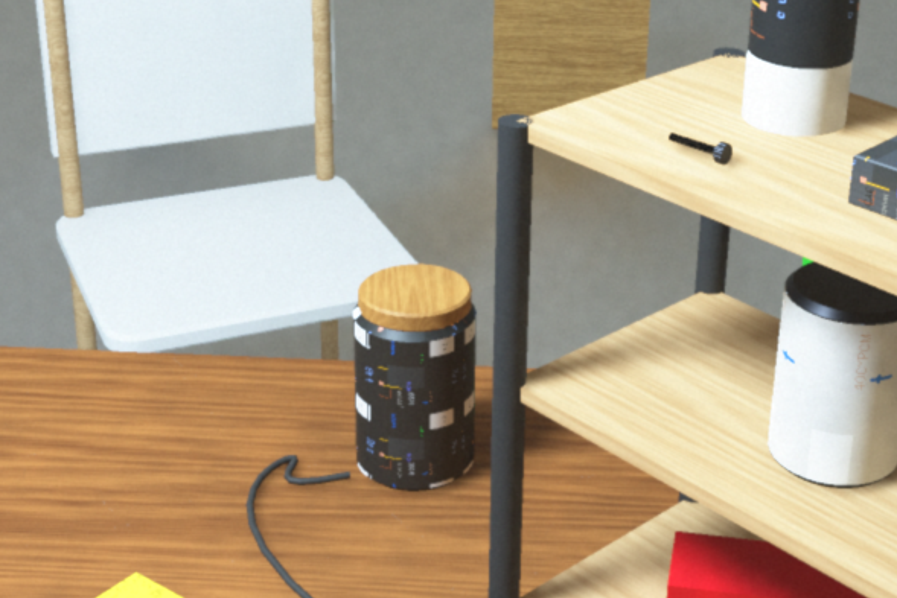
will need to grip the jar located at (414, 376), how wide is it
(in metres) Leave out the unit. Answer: 0.086
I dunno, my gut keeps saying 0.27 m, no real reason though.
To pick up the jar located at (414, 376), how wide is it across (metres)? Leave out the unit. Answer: 0.086
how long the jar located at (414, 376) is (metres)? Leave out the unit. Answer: 0.165
